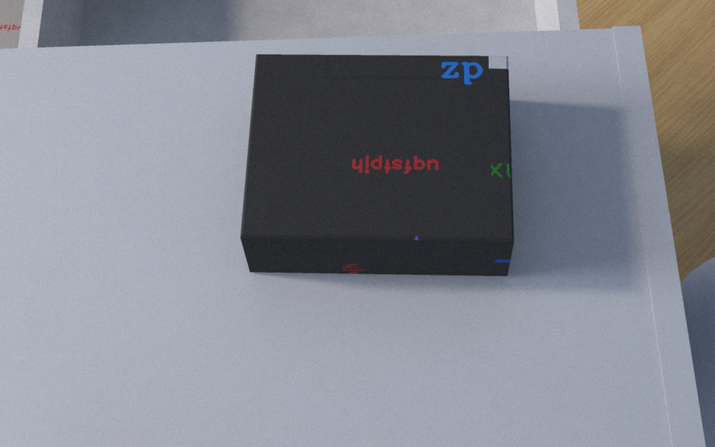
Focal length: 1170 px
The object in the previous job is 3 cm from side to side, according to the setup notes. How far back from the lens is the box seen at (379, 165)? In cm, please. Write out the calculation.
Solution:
Physical size ≈ 8.7 cm
Opposite edges: (247, 163), (511, 166)
Size in pixels = √((511 - 247)² + (166 - 163)²) = 264 px
Distance from the camera = focal length · physical size / size in pixels = 1170 · 8.7 / 264 = 38.6 cm
